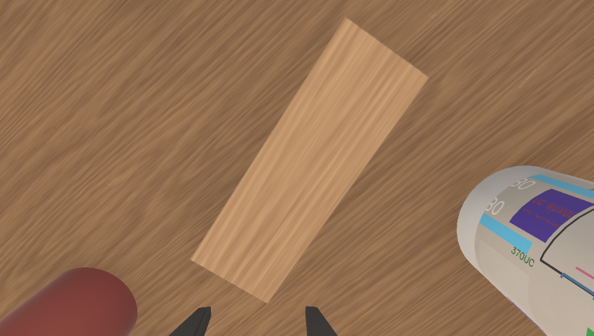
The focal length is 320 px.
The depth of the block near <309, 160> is 120 millimeters.
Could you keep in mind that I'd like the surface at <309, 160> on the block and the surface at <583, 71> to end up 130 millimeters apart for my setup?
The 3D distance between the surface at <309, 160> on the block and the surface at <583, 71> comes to 120 millimeters.
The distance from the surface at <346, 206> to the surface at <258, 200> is 43 millimeters.
